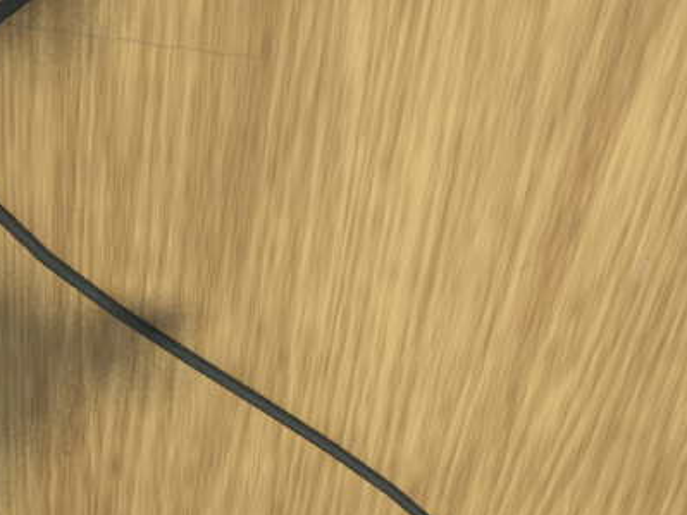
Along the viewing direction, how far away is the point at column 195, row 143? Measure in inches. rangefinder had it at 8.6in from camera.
8.6in.

